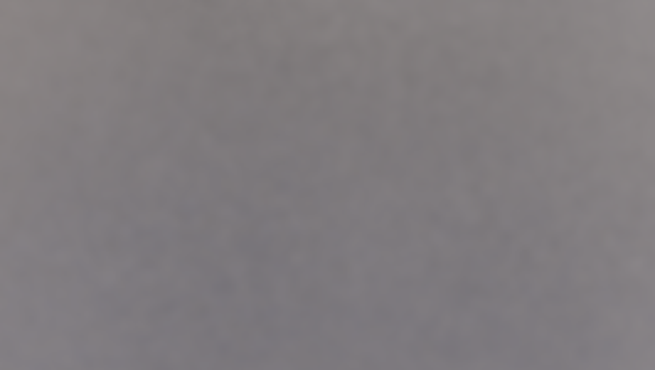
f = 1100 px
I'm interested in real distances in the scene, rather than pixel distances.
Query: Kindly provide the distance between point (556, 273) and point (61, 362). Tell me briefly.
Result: Roughly 5.2 cm in a straight line.
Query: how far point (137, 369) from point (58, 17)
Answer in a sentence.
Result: I get 3.6 cm.
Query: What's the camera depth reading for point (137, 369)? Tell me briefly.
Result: Somewhere near 11.4 cm.
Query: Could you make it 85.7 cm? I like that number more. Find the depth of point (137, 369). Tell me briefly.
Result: About 11.4 cm.
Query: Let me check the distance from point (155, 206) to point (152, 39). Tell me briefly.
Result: Around 1.6 cm.
